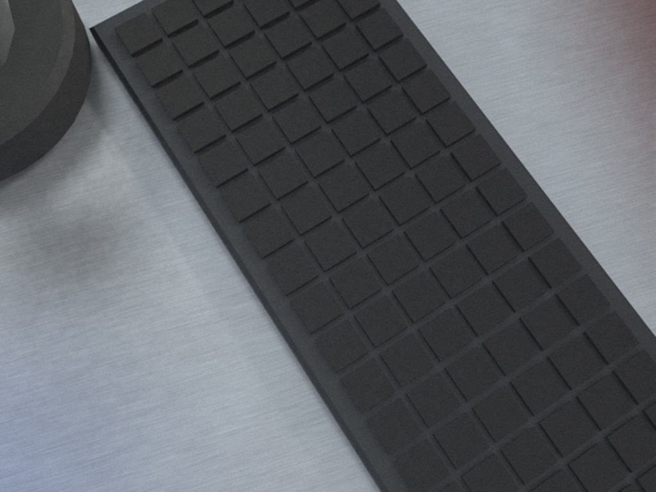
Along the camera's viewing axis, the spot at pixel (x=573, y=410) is 31.4 cm out.
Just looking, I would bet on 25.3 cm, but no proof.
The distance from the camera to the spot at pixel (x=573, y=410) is 31.4 cm.
